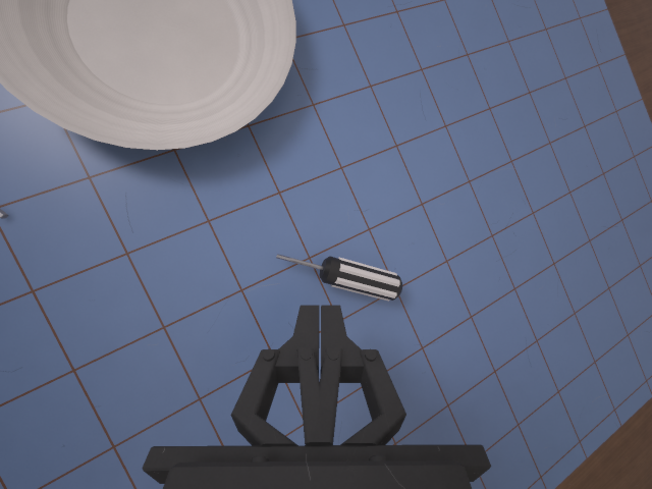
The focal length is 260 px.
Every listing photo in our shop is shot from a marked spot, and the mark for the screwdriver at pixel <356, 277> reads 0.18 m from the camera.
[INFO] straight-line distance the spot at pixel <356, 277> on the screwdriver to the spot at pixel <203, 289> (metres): 0.103
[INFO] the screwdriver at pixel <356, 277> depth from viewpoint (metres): 0.18
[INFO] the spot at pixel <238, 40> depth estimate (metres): 0.187
